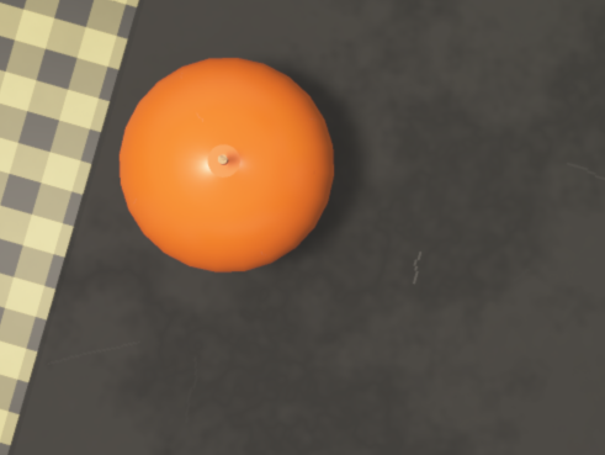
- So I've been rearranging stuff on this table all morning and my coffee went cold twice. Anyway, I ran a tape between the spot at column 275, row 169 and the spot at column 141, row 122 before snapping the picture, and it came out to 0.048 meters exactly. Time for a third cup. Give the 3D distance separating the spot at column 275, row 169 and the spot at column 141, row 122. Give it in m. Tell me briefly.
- I get 0.048 meters.
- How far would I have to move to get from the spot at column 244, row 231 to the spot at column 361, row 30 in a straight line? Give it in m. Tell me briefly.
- I get 0.103 meters.
